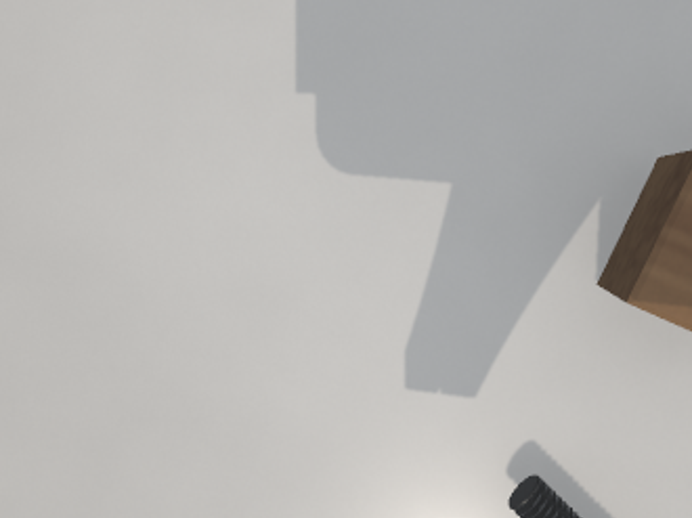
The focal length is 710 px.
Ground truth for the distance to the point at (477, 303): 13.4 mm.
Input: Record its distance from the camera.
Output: It looks closer to 13.4 cm, so I'd double-check that 13.4 mm.
